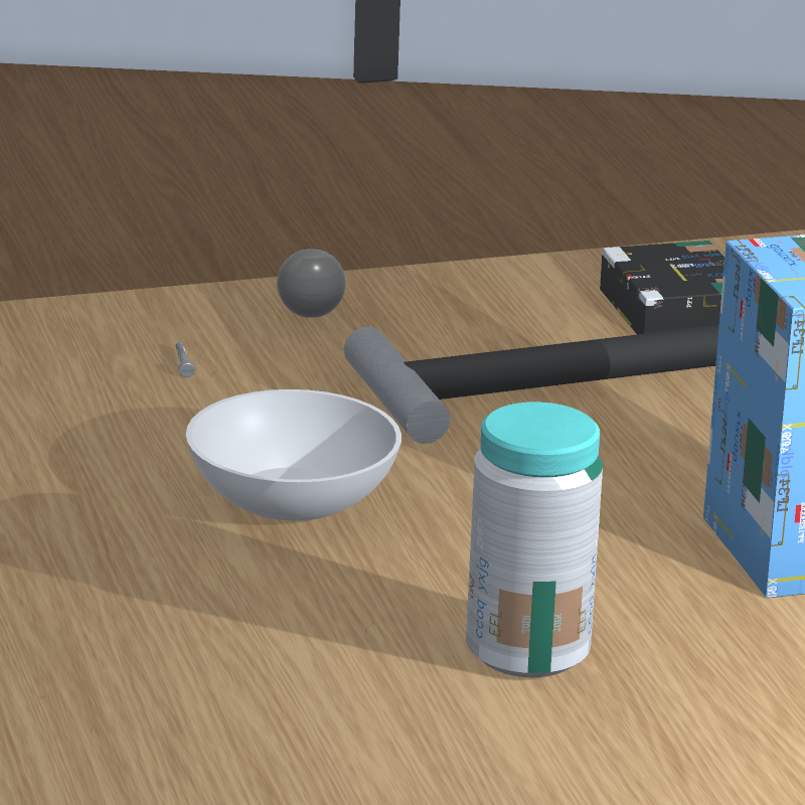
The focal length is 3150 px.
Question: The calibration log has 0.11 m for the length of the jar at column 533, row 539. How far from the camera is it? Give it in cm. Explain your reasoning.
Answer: Real size = 11.0 cm, as given
Endpoints: (528, 677), (541, 402)
Size in pixels = √((541 - 528)² + (677 - 402)²) = 275 px
Depth = focal length × real size / size in pixels = 3150 × 11.0 / 275 = 126.0 cm
